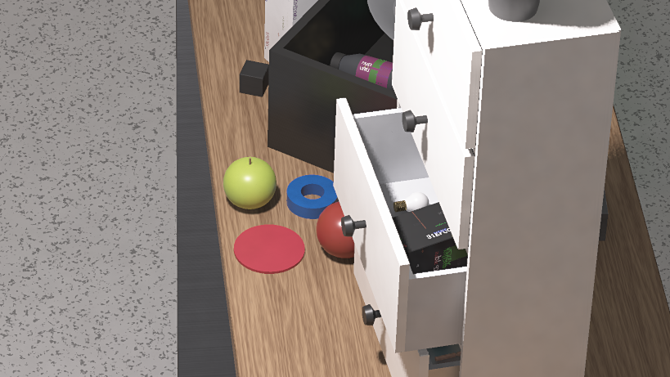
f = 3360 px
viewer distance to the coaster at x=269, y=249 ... 4.47 m
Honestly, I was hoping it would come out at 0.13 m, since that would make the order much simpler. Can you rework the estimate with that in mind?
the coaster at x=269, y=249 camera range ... 4.47 m
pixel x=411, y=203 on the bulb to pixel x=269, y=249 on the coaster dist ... 0.28 m
